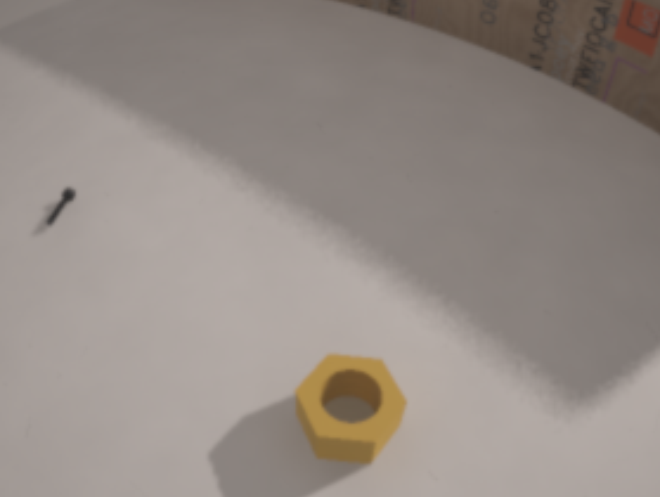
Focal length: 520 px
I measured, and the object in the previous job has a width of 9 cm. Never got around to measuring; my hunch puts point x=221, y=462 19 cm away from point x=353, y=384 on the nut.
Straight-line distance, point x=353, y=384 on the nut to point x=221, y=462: 6 cm.
